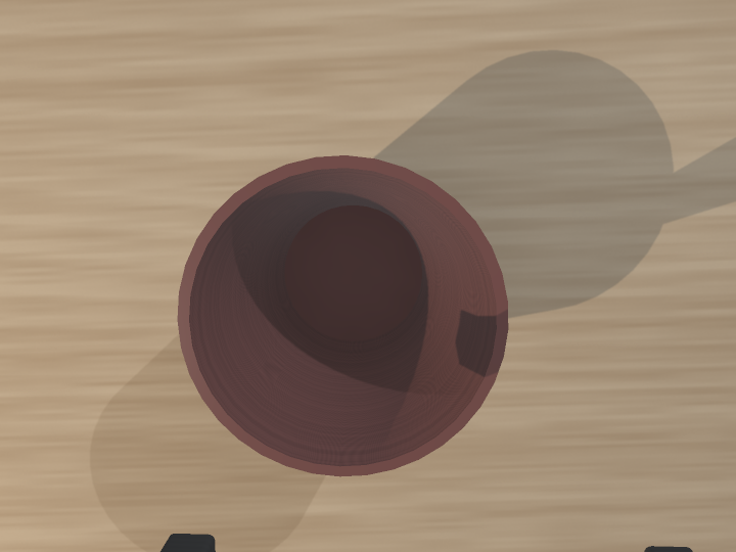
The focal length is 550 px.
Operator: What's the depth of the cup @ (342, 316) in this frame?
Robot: 0.214 m
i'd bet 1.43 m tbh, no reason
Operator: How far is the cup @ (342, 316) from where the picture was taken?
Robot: 0.214 m
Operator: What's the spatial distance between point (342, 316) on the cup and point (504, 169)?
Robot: 0.084 m
